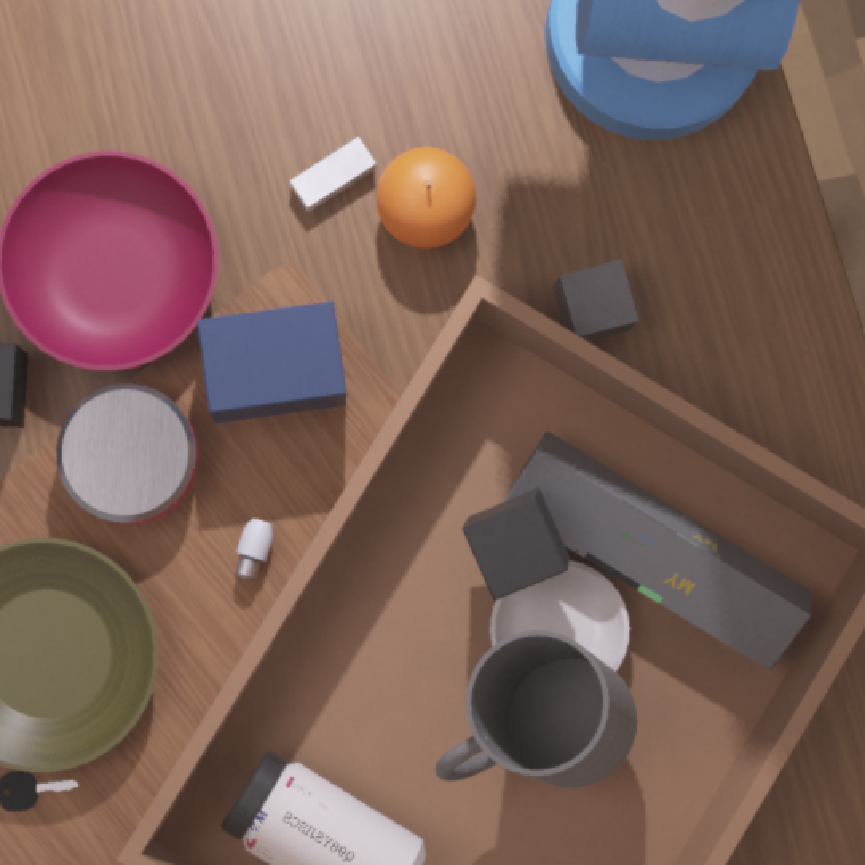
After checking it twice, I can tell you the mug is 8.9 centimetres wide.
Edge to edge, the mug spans 8.9 centimetres.
